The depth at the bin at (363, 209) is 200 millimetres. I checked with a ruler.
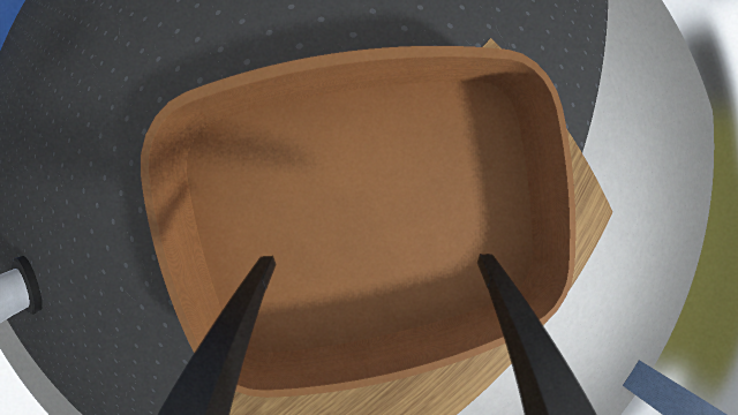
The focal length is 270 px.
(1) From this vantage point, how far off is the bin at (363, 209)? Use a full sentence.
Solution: The camera depth at the bin at (363, 209) is 200 millimetres.
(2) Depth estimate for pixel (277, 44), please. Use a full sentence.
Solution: The distance between the lens and pixel (277, 44) is 182 millimetres.
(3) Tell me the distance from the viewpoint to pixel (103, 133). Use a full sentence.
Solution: The range from the camera to pixel (103, 133) is 165 millimetres.
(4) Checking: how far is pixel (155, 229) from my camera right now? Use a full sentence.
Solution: The camera depth at pixel (155, 229) is 133 millimetres.
